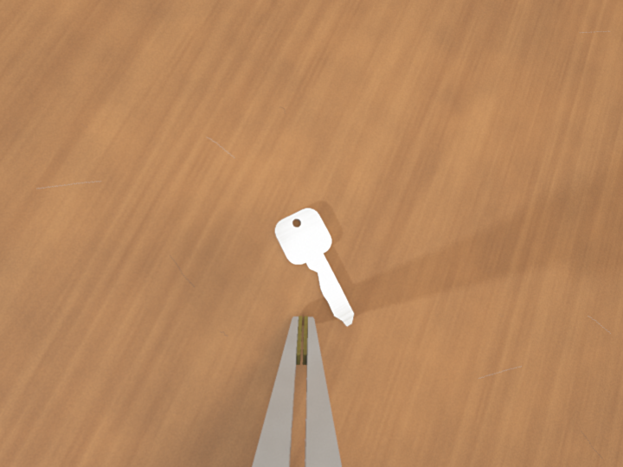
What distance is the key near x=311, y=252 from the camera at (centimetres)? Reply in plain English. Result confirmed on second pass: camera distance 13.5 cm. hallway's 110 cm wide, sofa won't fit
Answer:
It's 13.5 cm.
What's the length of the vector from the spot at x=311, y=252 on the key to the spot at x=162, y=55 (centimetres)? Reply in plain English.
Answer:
13.6 cm
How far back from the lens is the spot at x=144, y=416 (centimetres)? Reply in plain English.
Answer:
It's 12 cm away.
